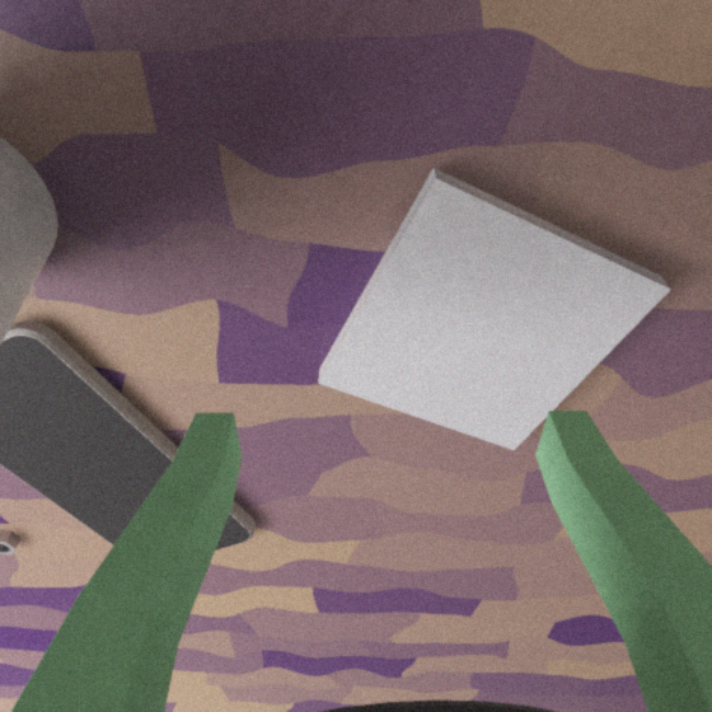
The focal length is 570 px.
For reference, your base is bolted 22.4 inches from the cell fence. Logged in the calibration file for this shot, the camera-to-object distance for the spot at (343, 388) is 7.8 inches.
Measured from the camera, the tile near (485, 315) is 7 inches away.
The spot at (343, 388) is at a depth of 7.8 inches.
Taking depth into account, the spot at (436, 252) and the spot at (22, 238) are 4.3 inches apart.
